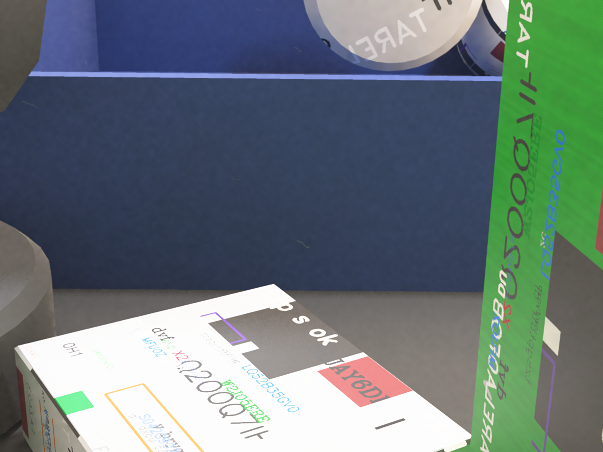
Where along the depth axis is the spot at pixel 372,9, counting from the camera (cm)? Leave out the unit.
48.5
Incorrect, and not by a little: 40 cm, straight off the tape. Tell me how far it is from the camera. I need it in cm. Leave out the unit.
40
